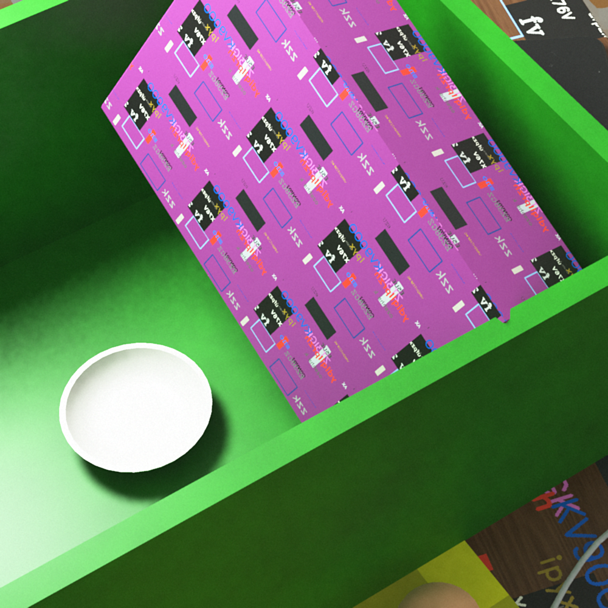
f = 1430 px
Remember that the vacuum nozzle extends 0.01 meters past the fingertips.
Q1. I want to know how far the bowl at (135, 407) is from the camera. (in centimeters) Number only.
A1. 76.5

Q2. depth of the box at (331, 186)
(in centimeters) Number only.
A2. 63.8

